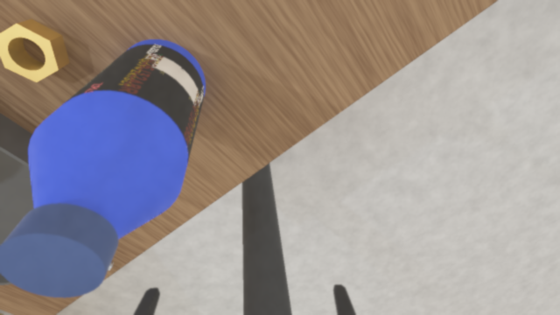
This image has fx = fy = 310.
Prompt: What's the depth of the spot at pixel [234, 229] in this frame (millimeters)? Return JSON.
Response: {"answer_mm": 1271}

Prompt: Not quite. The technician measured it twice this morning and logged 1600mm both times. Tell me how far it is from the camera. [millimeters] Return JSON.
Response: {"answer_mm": 1600}

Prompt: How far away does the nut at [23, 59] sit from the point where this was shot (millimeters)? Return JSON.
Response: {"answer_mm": 264}

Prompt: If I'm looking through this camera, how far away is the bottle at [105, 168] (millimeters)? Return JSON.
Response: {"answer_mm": 142}

